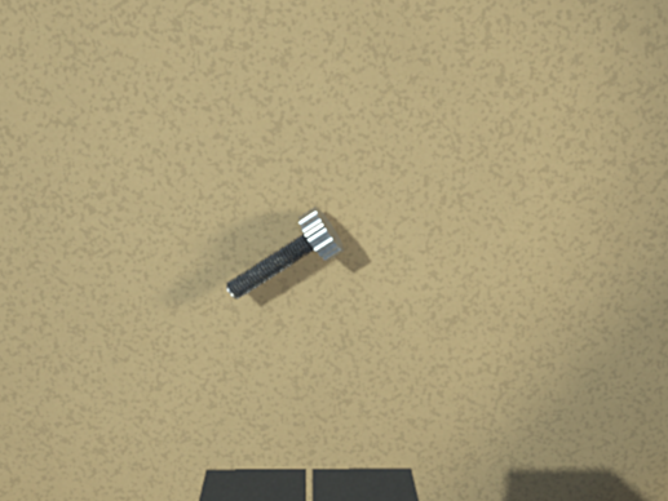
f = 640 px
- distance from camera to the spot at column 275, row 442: 0.168 metres
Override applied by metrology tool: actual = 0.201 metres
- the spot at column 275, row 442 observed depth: 0.201 metres
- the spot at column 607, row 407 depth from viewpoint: 0.198 metres
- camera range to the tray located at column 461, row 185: 0.177 metres
